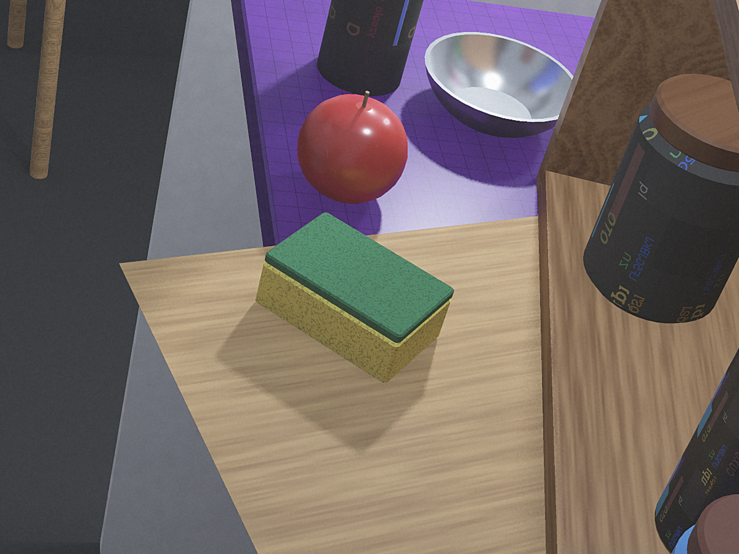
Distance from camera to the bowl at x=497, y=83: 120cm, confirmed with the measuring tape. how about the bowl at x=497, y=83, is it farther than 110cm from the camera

yes

